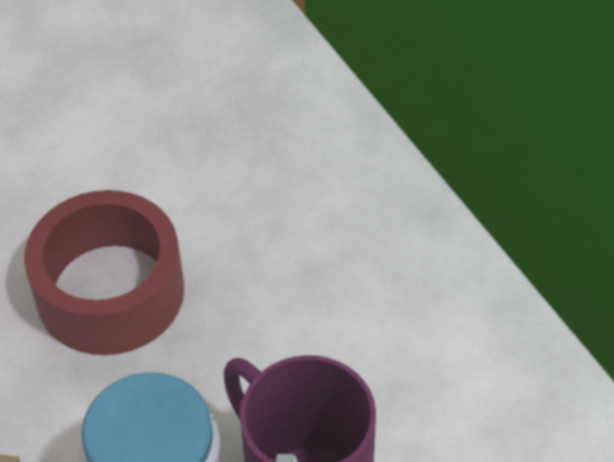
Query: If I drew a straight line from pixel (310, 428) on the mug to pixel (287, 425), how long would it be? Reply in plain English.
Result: It's about 1.6 centimetres.
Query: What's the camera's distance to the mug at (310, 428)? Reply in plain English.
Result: Around 88.5 centimetres.
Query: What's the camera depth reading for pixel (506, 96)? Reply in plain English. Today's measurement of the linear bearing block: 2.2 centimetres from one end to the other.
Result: About 138.9 centimetres.
